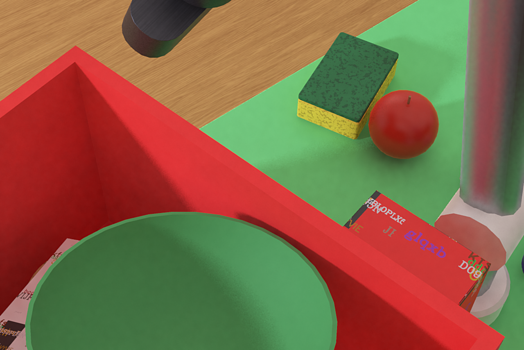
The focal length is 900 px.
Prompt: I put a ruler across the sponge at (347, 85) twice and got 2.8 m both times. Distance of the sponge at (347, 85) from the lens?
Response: 36.2 in.

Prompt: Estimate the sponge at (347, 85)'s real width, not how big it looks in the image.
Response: About 2.8 in, going by the photo. Is 2.8 m a typo?

